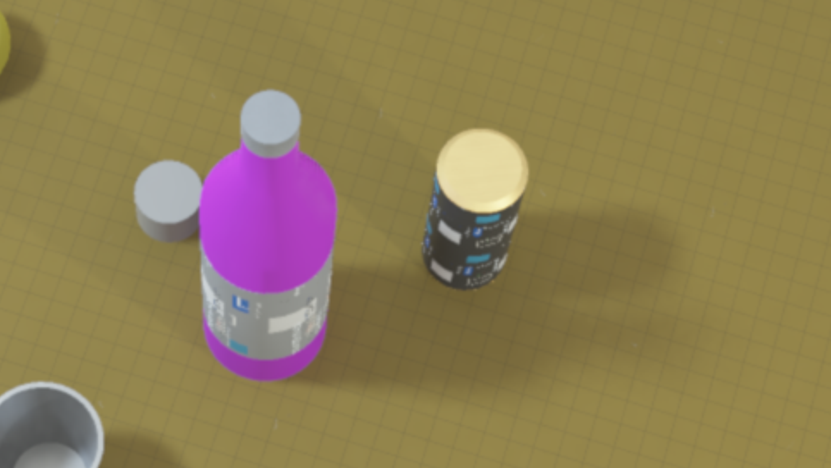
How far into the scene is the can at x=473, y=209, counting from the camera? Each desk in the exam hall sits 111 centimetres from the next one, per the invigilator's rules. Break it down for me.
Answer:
Physical size ≈ 5.2 cm
Endpoints: (431, 198), (515, 221)
Apparent size = √((515 − 431)² + (221 − 198)²) = 87 px
Focal length ≈ 2430 px
Depth = focal length × physical size / apparent size = 2430 × 5.2 / 87 = 145.2 cm
